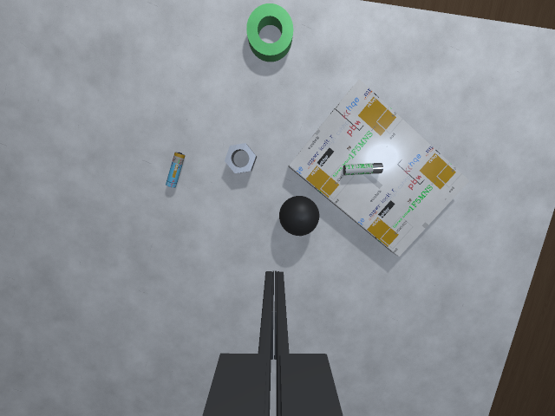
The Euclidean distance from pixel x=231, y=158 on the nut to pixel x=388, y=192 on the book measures 225 mm.
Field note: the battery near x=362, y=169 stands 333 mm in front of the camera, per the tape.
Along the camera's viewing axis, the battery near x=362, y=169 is 333 mm out.
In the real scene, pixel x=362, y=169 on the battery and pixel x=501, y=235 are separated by 289 mm, point to point.
